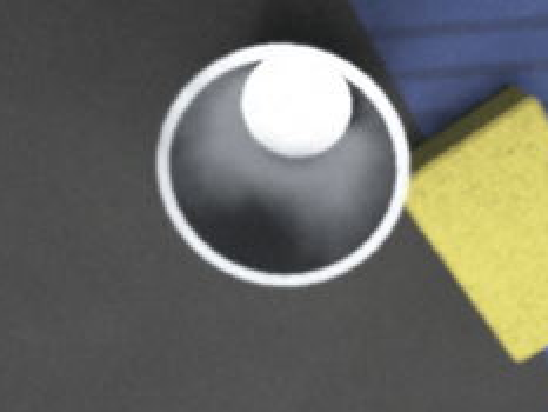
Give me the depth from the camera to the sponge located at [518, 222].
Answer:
26 centimetres
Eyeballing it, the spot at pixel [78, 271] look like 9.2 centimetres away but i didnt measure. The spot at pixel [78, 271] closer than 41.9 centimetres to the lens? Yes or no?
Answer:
Yes
